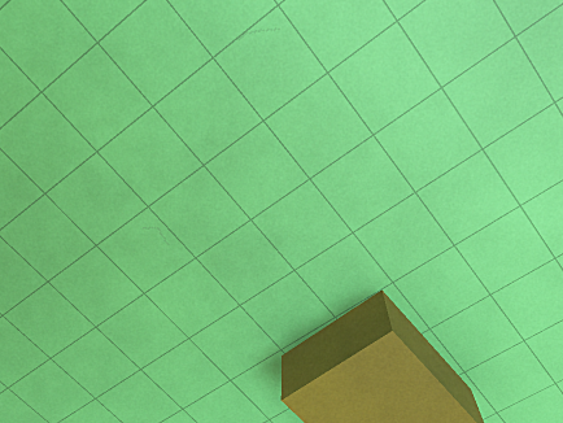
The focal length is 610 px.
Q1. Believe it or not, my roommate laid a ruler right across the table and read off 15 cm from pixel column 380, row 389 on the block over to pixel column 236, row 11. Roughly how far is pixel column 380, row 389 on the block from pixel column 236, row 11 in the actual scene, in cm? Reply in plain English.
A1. Straight line: 15 cm.

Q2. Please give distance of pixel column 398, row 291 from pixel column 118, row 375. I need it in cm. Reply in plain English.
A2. It comes to 12.9 cm.

